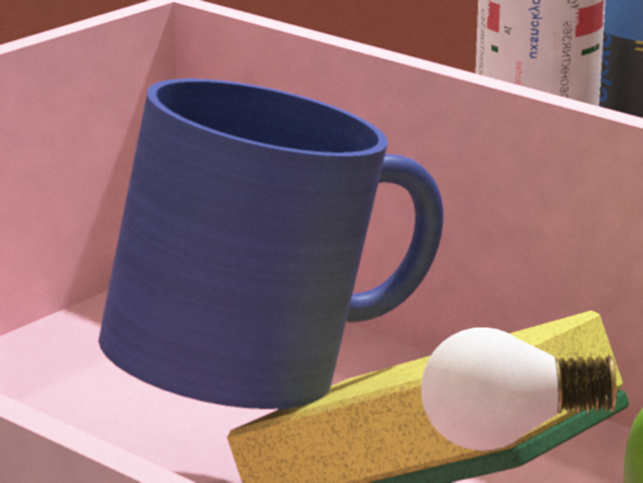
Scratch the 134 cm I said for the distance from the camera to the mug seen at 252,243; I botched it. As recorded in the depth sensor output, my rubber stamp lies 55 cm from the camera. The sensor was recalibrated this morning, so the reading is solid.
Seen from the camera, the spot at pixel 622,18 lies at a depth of 91 cm.
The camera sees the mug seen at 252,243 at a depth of 65 cm.
